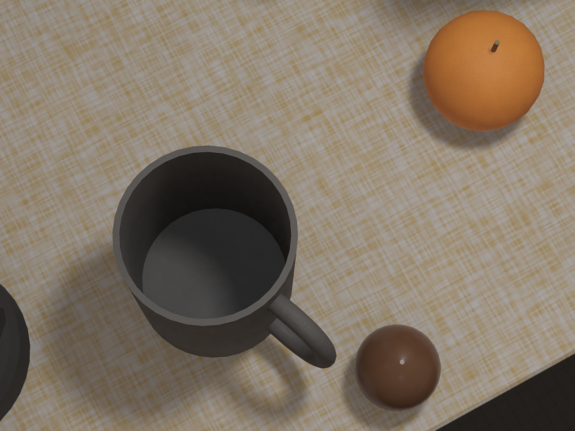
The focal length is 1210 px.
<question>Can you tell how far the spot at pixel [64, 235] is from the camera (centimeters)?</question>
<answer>Close to 63.3 centimetres.</answer>
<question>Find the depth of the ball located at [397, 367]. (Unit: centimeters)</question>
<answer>Close to 57.7 centimetres.</answer>
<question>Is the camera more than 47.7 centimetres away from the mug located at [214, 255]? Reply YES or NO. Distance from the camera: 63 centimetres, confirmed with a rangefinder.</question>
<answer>YES</answer>
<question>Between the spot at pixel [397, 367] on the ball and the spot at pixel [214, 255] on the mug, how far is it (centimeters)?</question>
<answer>Straight line: 11.7 centimetres.</answer>
